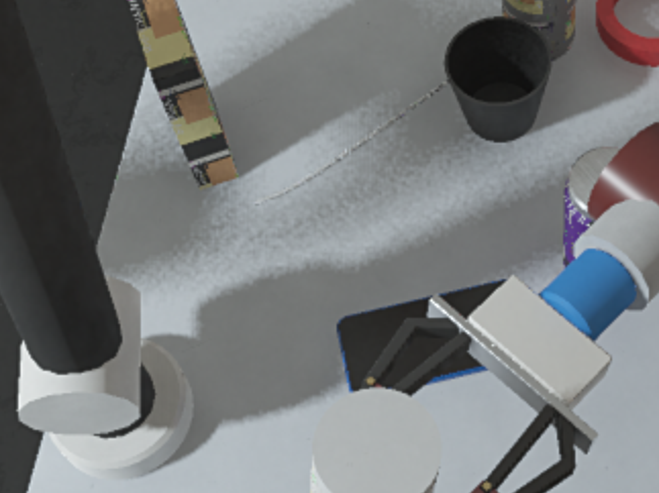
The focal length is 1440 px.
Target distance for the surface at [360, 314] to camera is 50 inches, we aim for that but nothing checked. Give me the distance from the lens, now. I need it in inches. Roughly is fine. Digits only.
47
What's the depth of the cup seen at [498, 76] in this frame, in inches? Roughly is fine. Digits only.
50
